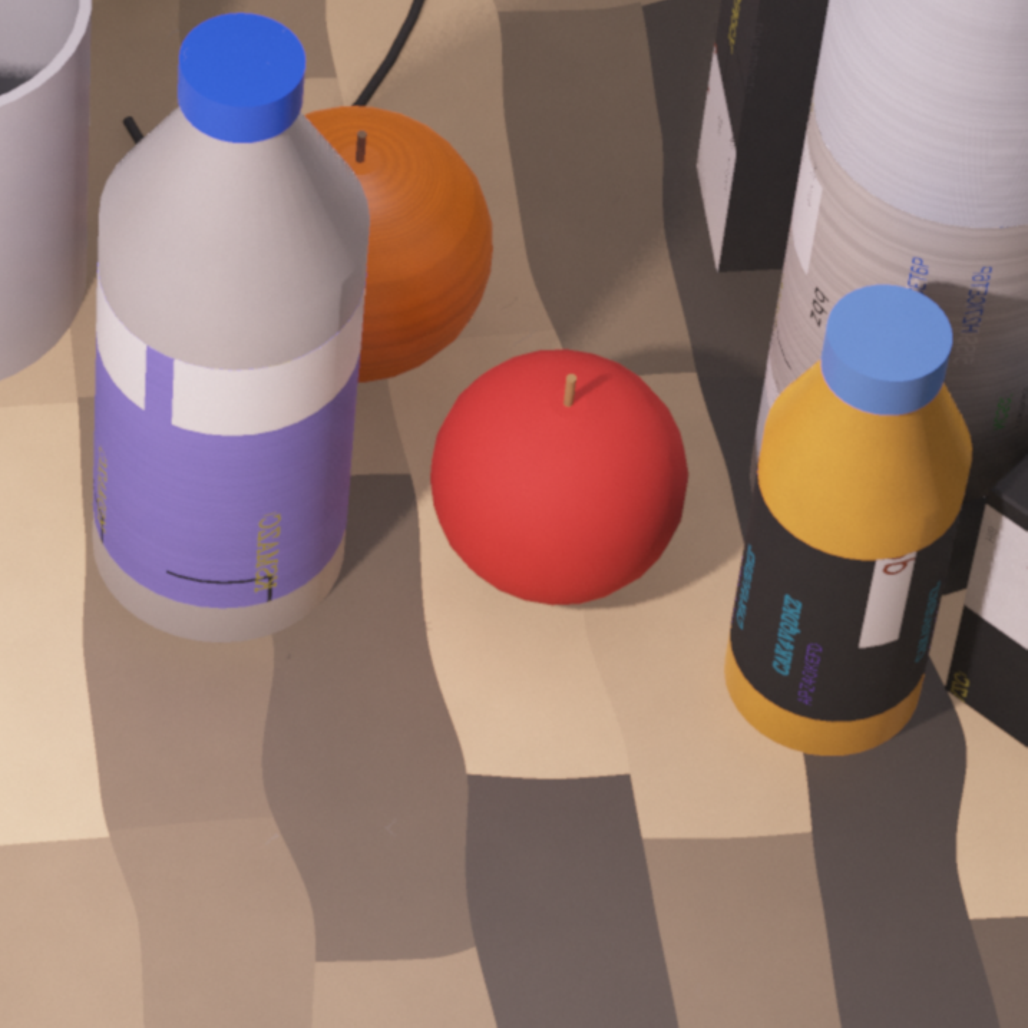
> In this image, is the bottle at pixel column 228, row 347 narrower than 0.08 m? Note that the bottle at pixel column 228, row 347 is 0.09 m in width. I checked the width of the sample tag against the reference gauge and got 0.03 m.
no
